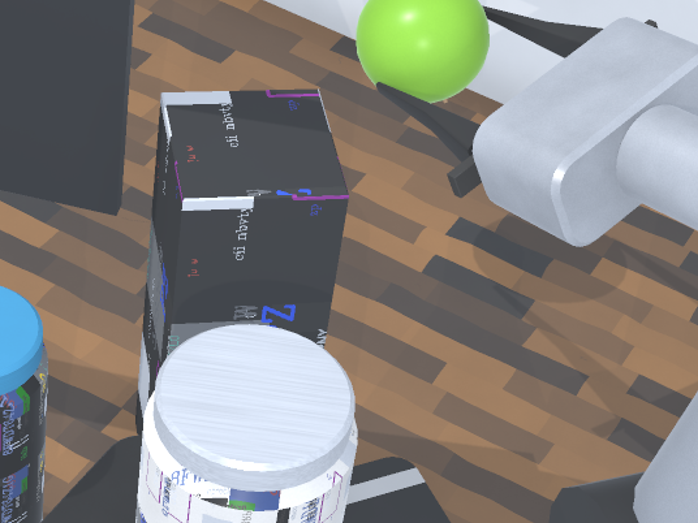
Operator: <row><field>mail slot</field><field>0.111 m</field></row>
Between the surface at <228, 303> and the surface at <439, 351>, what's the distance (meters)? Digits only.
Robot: 0.234
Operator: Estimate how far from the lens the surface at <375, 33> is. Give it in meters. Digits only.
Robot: 1.018
